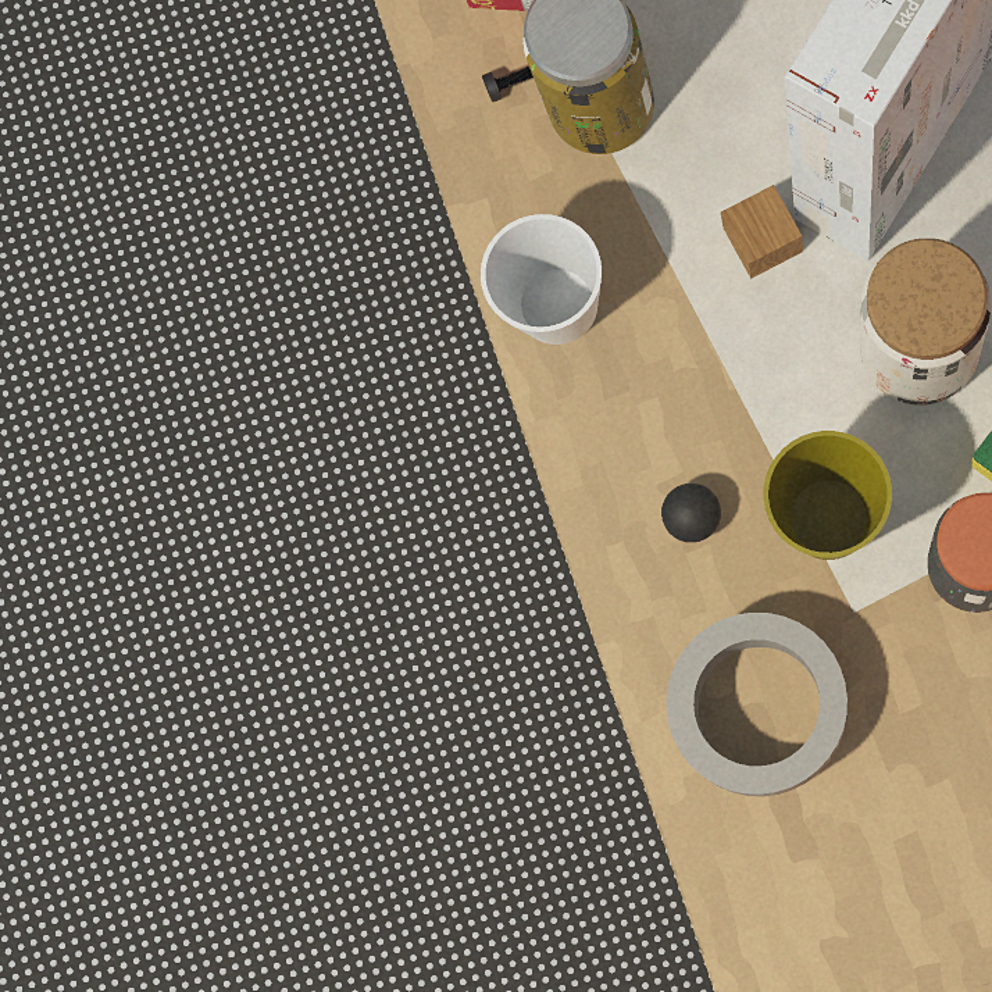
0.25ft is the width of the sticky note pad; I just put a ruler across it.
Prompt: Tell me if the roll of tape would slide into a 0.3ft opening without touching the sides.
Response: no

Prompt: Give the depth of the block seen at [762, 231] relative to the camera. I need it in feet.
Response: 4.8

